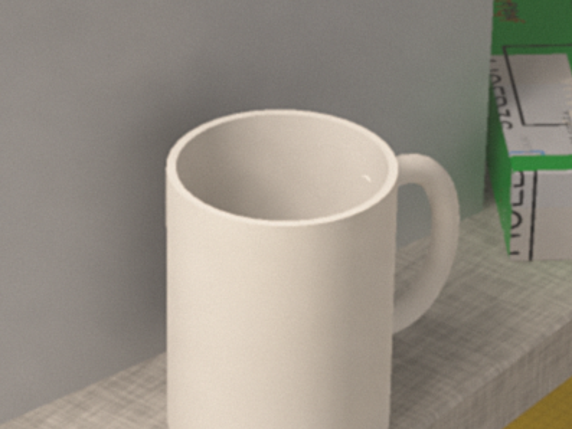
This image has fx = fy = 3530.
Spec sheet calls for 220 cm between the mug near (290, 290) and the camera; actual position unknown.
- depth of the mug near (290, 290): 116 cm
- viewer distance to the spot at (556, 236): 131.9 cm
